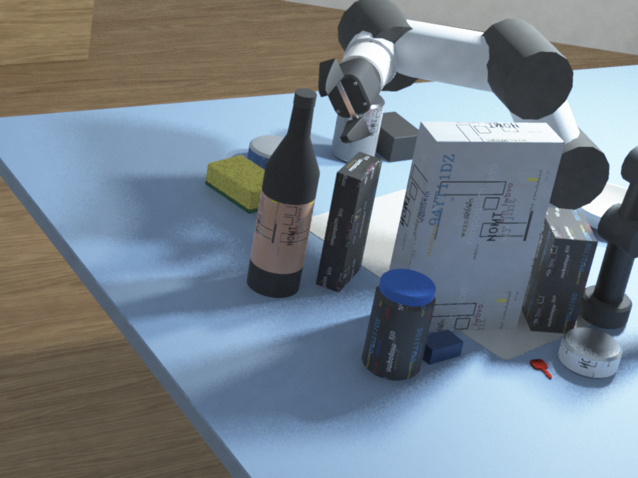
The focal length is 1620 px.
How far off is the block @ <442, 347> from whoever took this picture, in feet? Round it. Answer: 7 ft
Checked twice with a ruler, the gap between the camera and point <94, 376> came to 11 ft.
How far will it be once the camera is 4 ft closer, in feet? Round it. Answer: 7 ft
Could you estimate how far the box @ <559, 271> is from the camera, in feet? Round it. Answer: 8 ft
